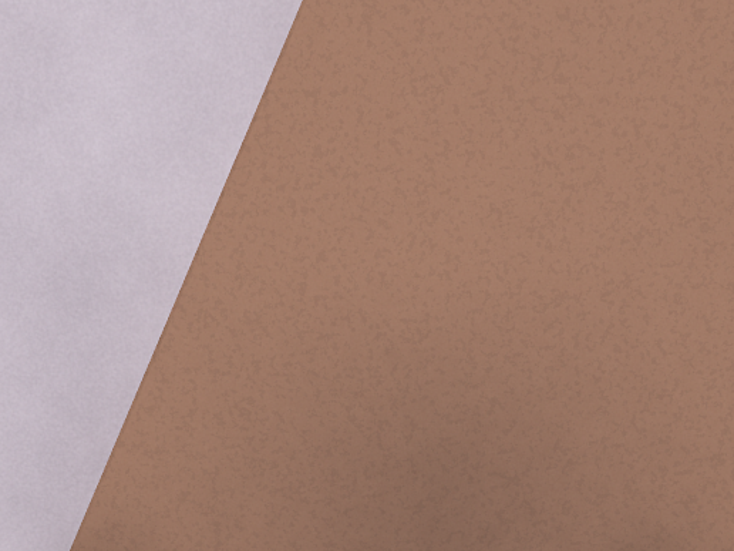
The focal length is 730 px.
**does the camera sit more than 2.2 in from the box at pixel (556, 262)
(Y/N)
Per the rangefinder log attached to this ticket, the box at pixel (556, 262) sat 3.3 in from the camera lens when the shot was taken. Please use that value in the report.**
Y

